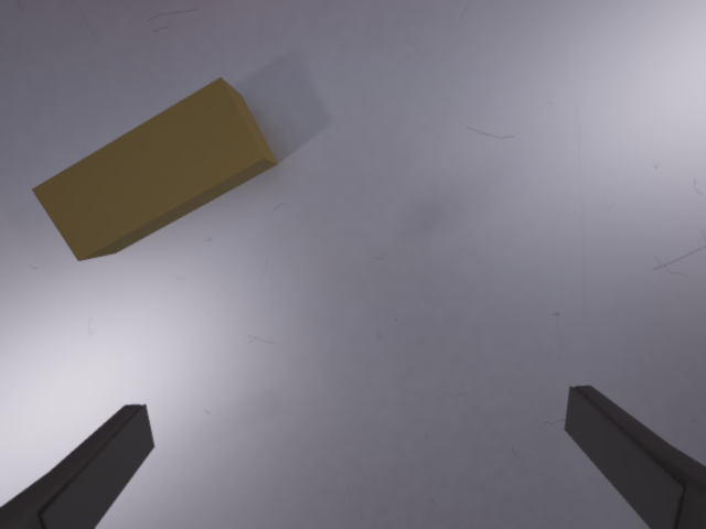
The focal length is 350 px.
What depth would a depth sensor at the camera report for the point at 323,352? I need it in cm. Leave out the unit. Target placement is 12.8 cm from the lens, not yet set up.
15.8
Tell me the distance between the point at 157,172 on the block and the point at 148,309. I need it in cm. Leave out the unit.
6.5
